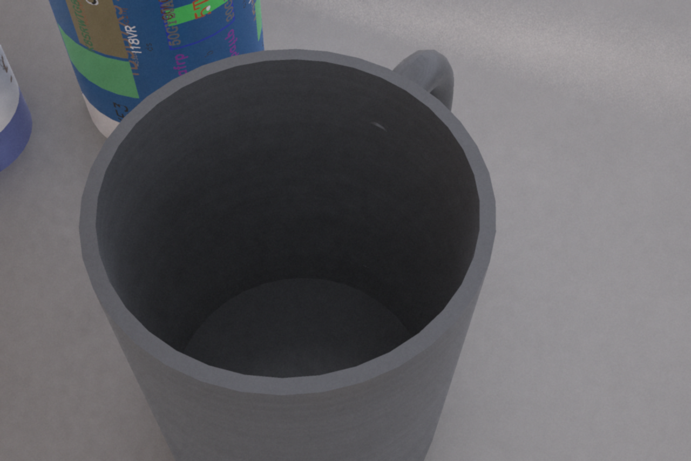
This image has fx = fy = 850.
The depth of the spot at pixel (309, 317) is 25 cm.
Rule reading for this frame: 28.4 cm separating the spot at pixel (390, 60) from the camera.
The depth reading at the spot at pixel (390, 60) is 28.4 cm.
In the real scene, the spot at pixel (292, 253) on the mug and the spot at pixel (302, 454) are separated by 8.1 cm, point to point.
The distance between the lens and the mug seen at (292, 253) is 22.3 cm.
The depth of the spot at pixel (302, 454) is 15 cm.
